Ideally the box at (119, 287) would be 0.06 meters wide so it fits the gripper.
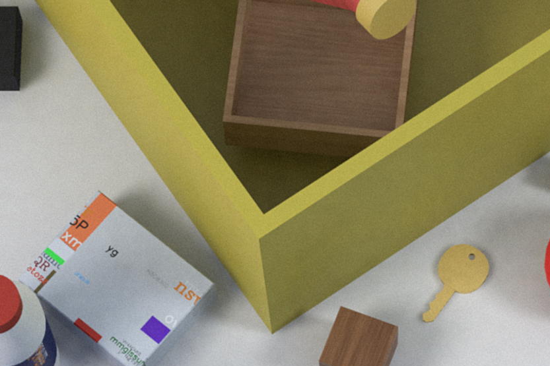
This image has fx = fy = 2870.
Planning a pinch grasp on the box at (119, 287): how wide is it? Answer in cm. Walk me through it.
Depth: about 161.1 cm
Edges: (56, 236), (181, 338)
Size in pixels = sqrt((181 - 56)^2 + (338 - 236)^2) = 161 px
Physical size = depth * size in pixels / focal length = 161.1 * 161 / 2870 = 9.0 cm
